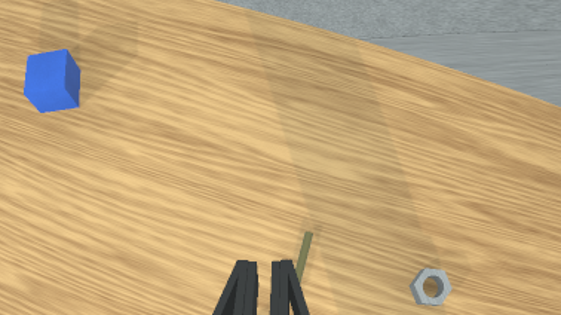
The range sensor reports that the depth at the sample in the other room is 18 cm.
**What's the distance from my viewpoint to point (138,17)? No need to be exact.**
31 cm

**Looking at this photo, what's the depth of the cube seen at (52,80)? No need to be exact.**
27 cm

